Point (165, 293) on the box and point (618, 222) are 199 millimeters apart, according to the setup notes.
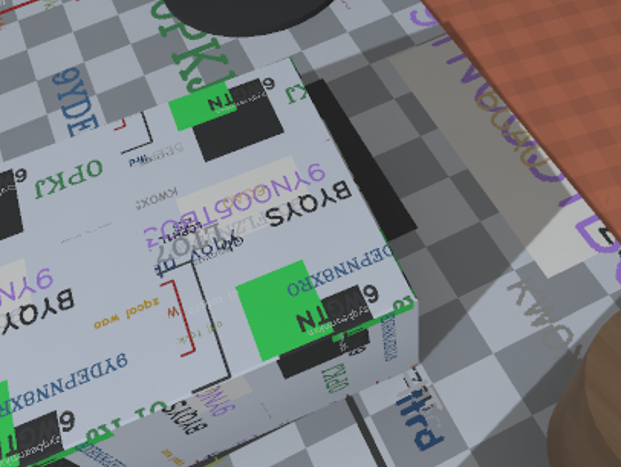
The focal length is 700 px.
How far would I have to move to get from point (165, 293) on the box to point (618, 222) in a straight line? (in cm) You said it's 19.9 cm.
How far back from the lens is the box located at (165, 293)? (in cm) Depth: 24.1 cm.
